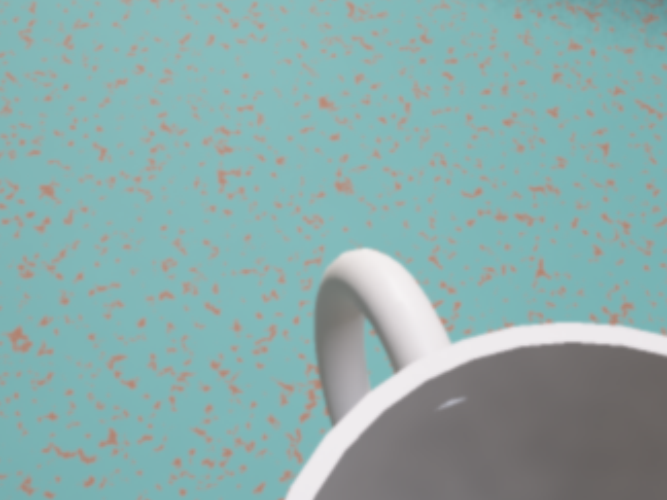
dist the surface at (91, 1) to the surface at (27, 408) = 13 centimeters
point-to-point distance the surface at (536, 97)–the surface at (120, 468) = 16 centimeters
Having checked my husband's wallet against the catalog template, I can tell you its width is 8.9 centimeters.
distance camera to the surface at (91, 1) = 28 centimeters
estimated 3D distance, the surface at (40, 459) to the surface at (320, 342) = 7 centimeters
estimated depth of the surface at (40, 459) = 20 centimeters
